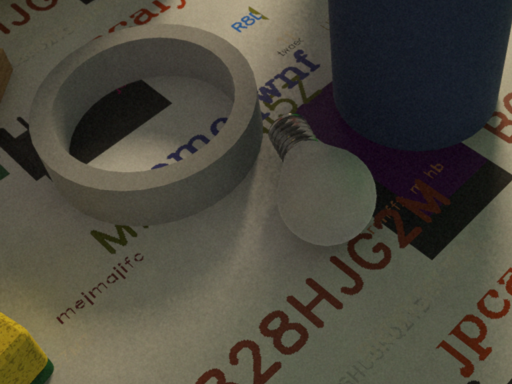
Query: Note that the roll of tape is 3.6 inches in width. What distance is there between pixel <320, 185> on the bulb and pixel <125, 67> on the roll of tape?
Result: 5.2 inches
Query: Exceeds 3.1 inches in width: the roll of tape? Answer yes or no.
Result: yes
